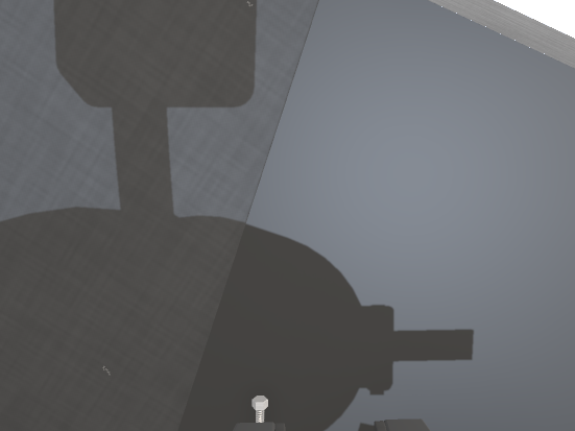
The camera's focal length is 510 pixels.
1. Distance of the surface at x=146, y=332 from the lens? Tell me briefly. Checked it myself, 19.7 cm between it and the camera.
The distance from the camera to the surface at x=146, y=332 is 19.7 cm.
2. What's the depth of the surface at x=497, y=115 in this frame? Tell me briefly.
The range from the camera to the surface at x=497, y=115 is 17.8 cm.
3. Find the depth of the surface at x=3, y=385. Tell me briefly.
Relative to the camera, the surface at x=3, y=385 sits at a depth of 20.2 cm.
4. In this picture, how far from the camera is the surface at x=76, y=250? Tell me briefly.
The distance from the camera to the surface at x=76, y=250 is 19.1 cm.
